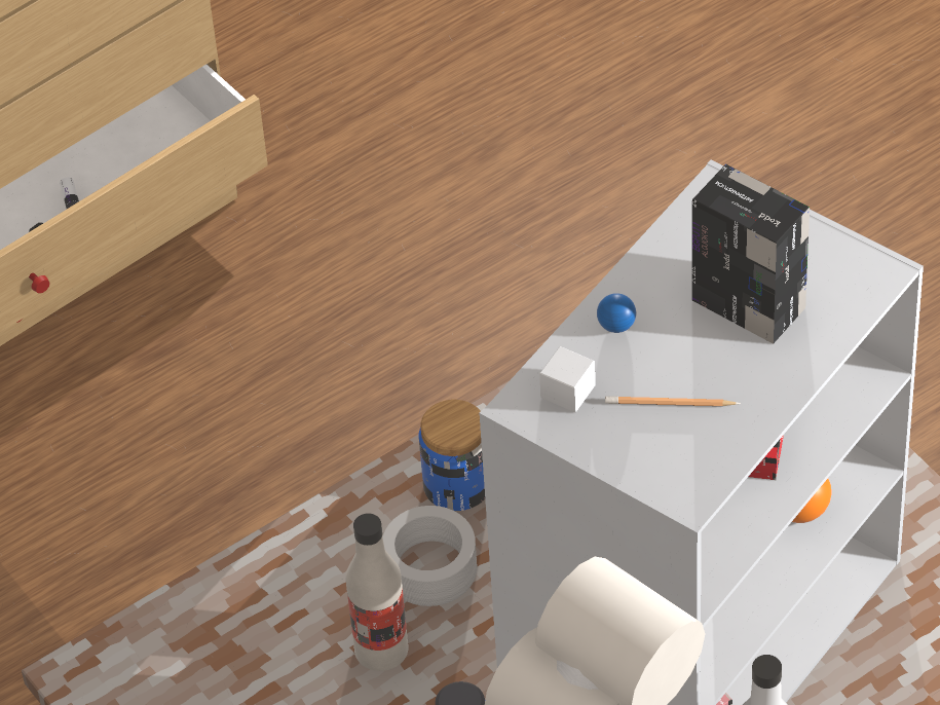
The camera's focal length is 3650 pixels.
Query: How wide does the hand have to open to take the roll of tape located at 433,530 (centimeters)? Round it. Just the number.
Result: 9
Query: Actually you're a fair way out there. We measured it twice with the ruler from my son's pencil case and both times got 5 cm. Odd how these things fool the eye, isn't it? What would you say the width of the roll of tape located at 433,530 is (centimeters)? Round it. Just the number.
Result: 5
